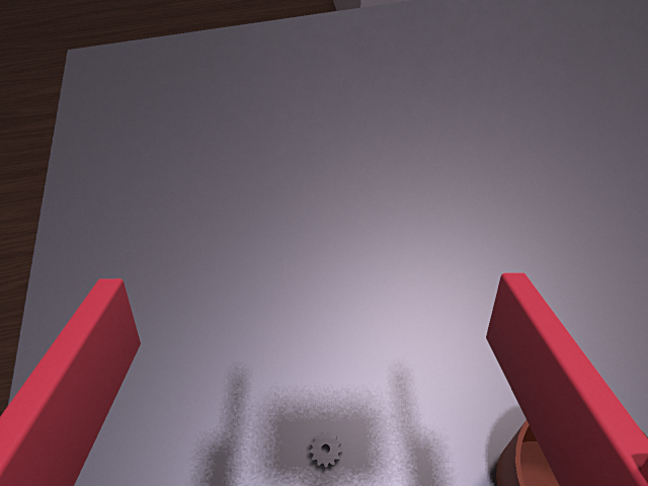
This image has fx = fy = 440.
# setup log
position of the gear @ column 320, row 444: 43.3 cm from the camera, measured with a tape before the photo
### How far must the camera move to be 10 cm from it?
That would be 33.3 cm.

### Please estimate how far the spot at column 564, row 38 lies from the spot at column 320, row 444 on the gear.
Straight line: 76.2 cm.

